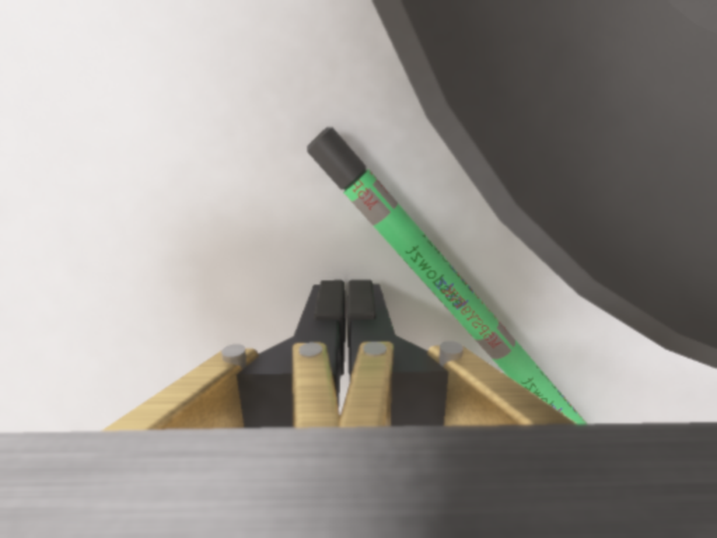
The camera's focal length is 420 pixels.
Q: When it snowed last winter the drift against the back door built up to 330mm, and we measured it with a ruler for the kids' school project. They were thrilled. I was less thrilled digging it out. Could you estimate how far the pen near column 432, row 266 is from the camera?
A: 109mm
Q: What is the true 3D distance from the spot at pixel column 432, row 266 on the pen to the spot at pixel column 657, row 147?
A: 57mm
